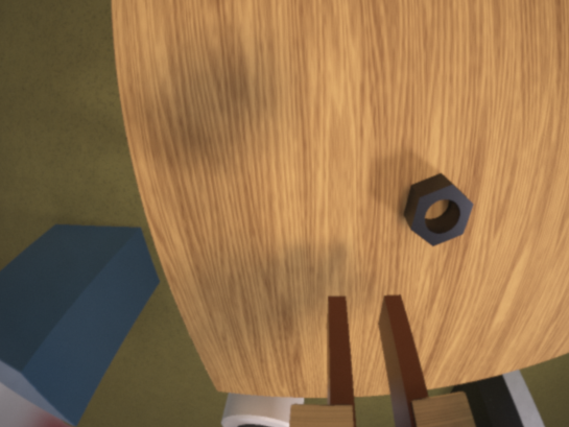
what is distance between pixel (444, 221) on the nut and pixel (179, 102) 16cm
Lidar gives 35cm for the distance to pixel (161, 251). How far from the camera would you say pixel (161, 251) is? 35cm
